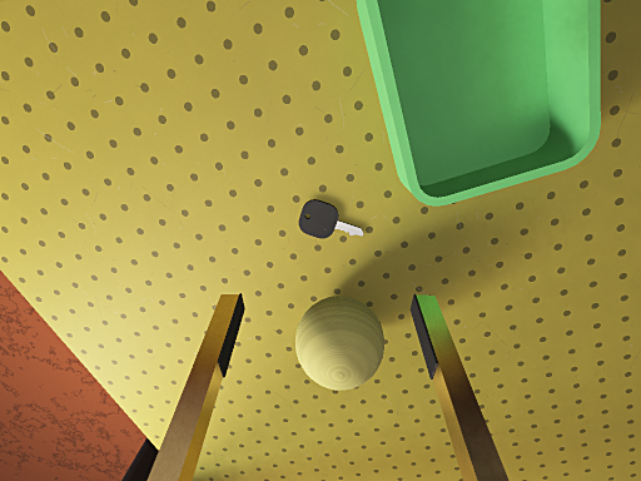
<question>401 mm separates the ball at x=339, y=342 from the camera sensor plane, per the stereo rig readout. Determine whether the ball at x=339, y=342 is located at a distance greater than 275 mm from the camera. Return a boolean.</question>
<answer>true</answer>
